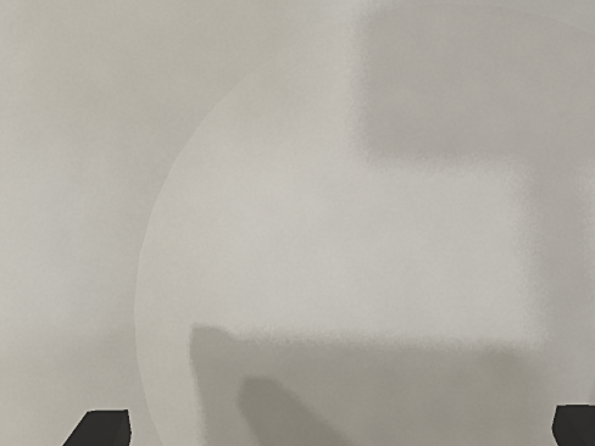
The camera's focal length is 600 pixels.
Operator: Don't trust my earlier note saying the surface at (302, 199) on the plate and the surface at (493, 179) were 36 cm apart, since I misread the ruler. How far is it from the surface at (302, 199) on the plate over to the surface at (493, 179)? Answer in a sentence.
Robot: It comes to 4.4 cm.
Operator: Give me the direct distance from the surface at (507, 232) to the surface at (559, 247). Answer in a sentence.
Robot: It's about 1.2 cm.
